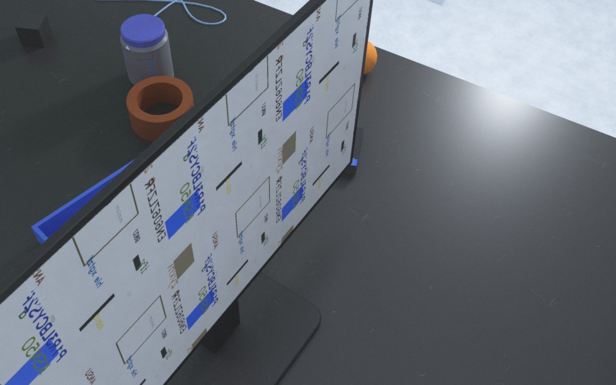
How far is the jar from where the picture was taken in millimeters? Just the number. 1164
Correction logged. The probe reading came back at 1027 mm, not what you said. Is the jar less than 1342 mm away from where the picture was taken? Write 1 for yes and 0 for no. 1
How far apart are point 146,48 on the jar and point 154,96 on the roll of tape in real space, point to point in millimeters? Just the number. 75
